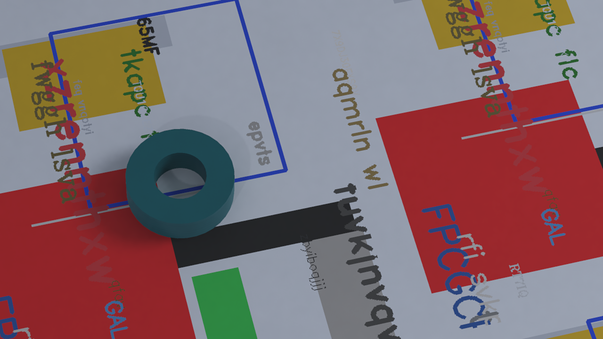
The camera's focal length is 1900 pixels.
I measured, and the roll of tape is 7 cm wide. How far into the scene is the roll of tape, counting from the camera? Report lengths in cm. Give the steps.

Actual size ≈ 7.0 cm (from the question)
Endpoints: (126, 183), (234, 183)
Size in pixels = 234 - 126 = 108 px
Depth = focal length × actual size / size in pixels = 1900 × 7.0 / 108 = 123.1 cm
